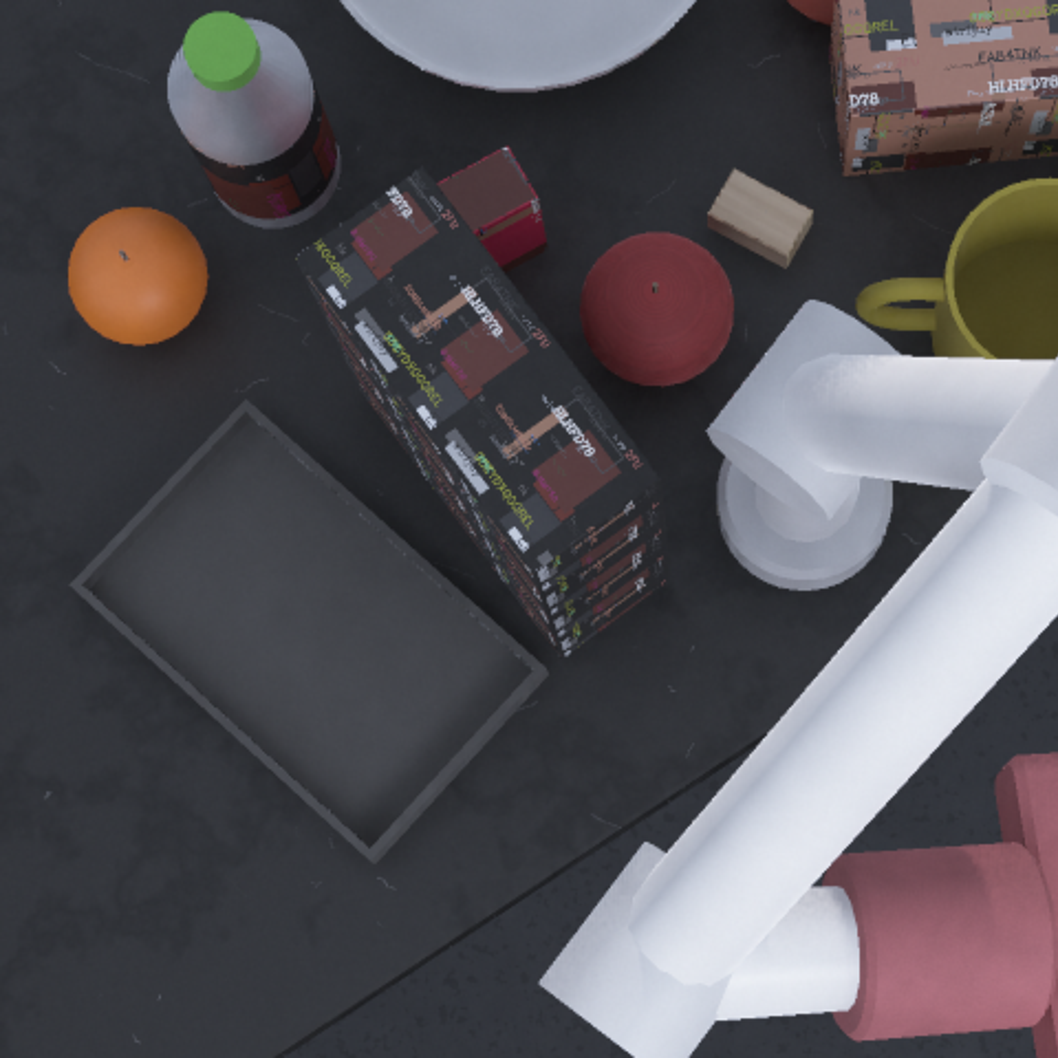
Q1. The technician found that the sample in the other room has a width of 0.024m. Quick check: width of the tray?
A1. My estimate is 0.11m.

